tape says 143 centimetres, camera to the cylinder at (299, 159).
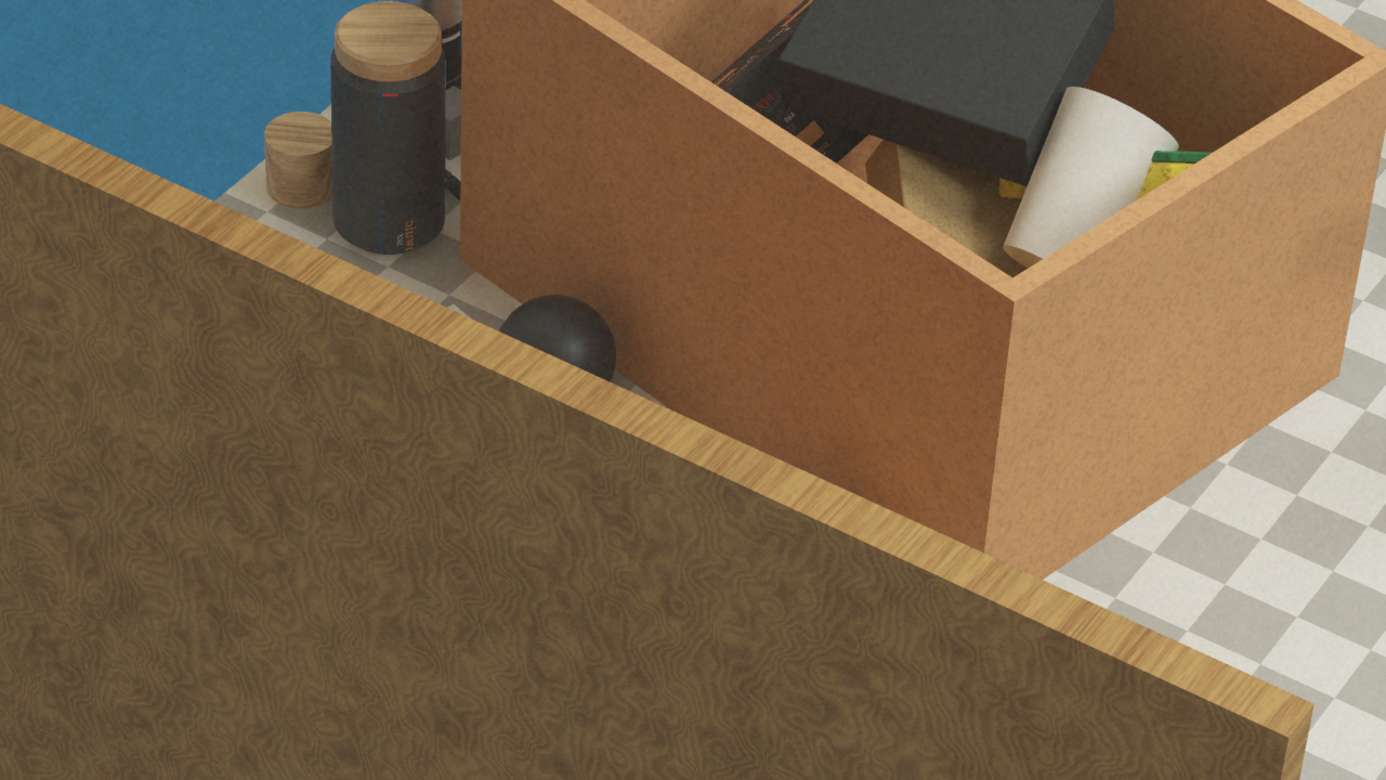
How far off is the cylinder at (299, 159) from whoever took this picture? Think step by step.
Depth = 143.0 cm (your figure)
Answer: 143.0 cm
